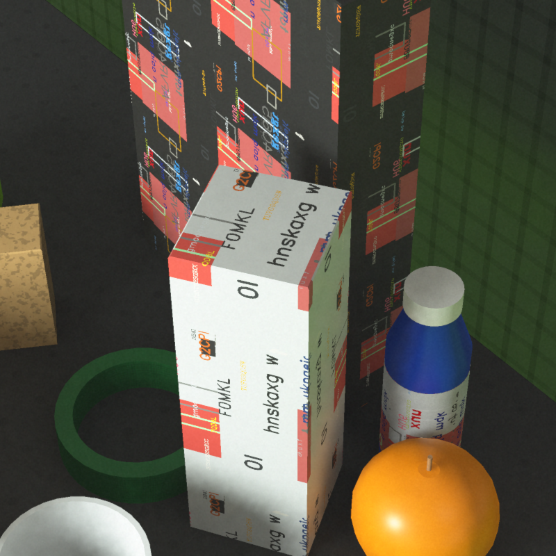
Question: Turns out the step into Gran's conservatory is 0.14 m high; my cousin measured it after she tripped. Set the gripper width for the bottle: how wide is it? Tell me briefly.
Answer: Around 0.04 m, I'd say.

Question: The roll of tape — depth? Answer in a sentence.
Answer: It's 0.83 m away.

